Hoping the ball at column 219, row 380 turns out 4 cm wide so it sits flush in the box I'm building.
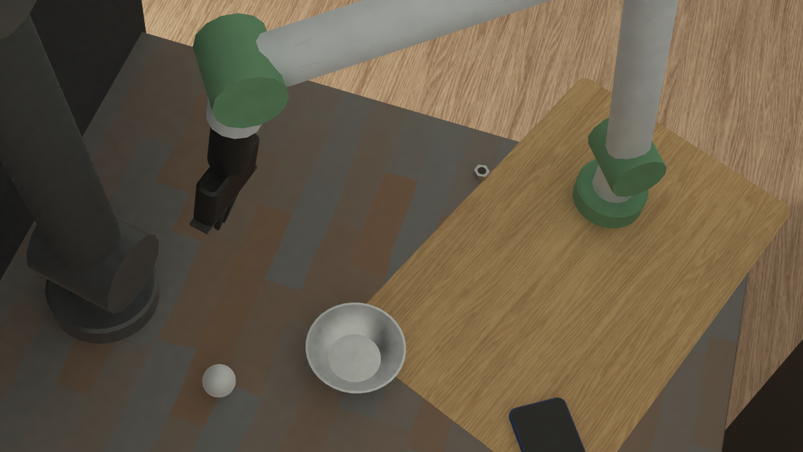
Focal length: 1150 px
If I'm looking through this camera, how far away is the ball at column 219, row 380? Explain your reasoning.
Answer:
Real size ≈ 3.9 cm
Opposite edges: (202, 380), (235, 380)
Size in pixels = 235 - 202 = 33 px
Distance from the camera = focal length × real size / size in pixels = 1150 × 3.9 / 33 = 135.9 cm
